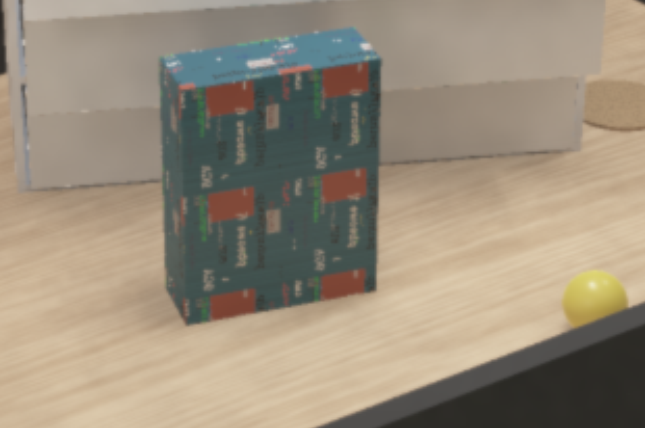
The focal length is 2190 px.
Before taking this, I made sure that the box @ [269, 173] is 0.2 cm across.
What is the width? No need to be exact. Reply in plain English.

0.2 cm can't be right. It looks like about 0.2 meters.

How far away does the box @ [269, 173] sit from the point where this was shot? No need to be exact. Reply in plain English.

Roughly 1.8 meters from the viewpoint.

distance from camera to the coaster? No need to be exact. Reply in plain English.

Close to 2.1 meters.

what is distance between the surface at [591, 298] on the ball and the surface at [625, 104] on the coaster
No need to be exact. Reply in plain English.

Somewhere around 0.4 meters.

